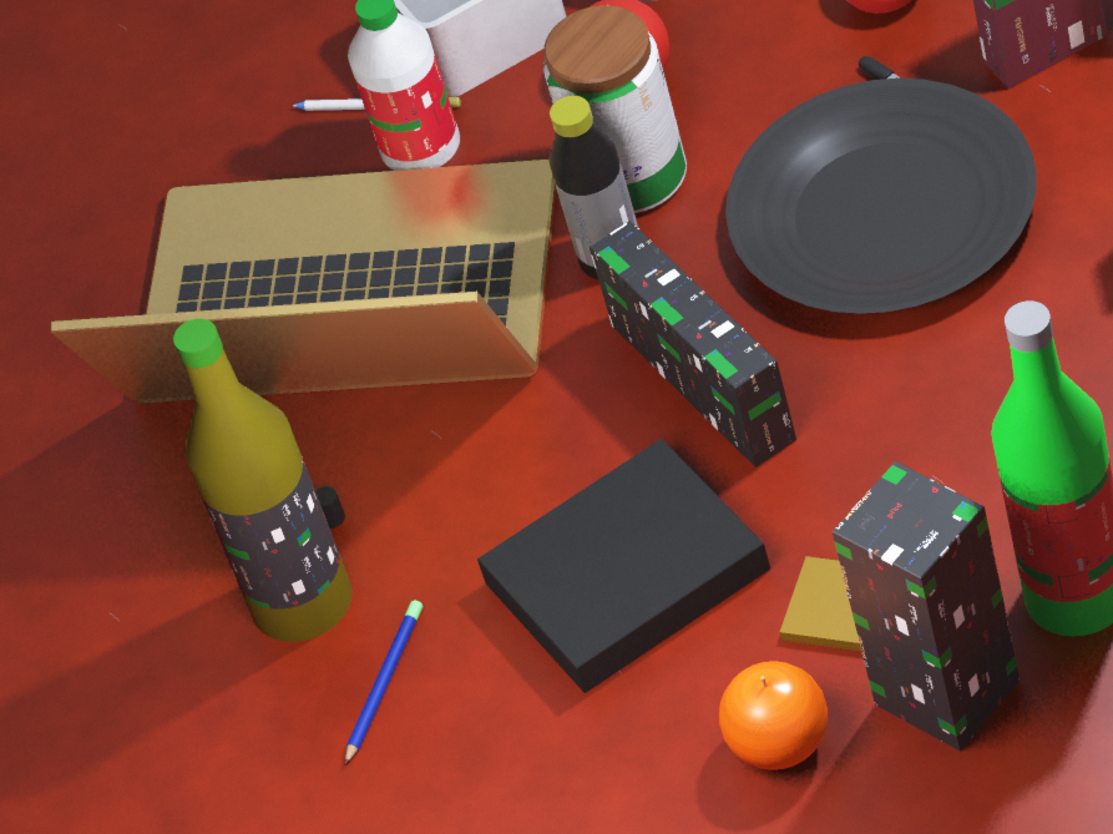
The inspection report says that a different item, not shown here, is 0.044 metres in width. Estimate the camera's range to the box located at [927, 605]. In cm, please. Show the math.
Actual size ≈ 10.1 cm
Edges: (856, 623), (1000, 587)
Size in the image = sqrt((1000 - 856)^2 + (623 - 587)^2) = 148 px
Focal length ≈ 4550 px
Distance = focal length * actual size / size in the image = 4550 * 10.1 / 148 = 310.5 cm
